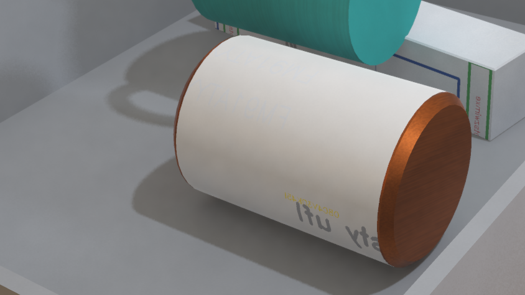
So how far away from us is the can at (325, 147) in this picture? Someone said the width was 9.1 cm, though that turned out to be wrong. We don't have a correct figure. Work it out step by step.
Real size ≈ 7.2 cm
Edges: (290, 225), (352, 64)
Size in pixels = √((352 − 290)² + (225 − 64)²) = 173 px
Focal length ≈ 1080 px
Distance from the camera = focal length × real size / size in pixels = 1080 × 7.2 / 173 = 44.9 cm
